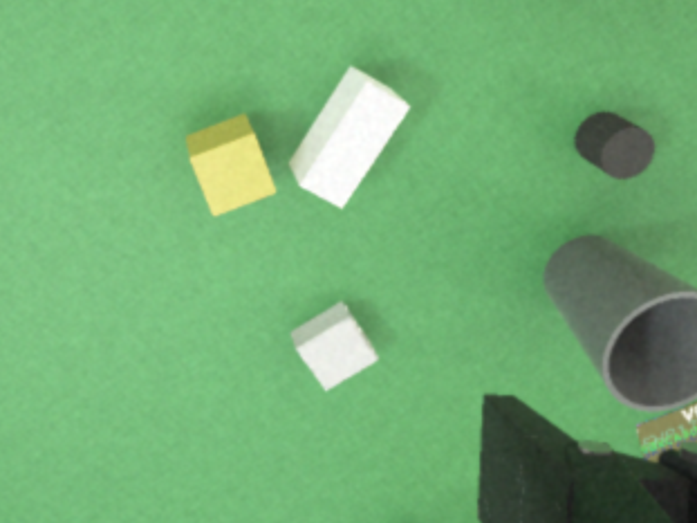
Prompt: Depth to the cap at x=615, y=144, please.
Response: 18 inches.

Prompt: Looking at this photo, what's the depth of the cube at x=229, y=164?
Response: 16 inches.

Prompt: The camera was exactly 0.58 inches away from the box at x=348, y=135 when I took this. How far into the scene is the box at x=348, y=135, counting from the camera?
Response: I think there's been a mix-up: it looks like 16.3 inches, not 0.58 inches.

